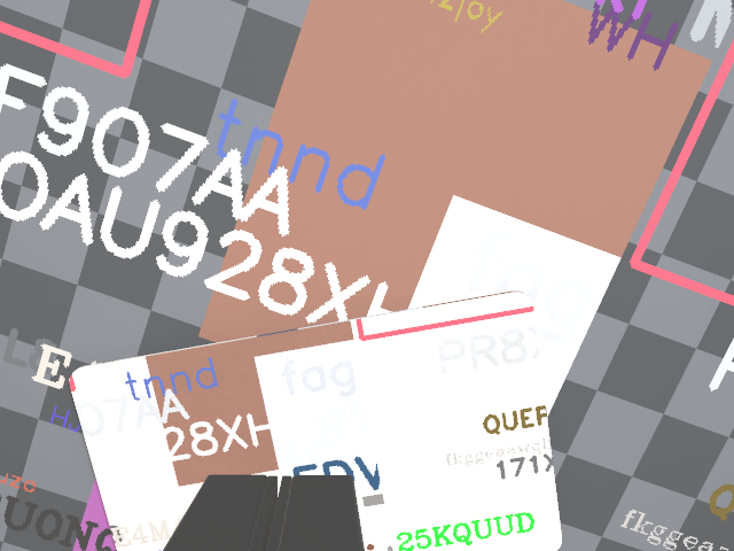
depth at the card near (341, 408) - 12.2 centimetres.
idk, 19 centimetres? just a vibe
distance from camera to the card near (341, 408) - 12.2 centimetres.
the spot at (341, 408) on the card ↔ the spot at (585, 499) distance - 5.1 centimetres.
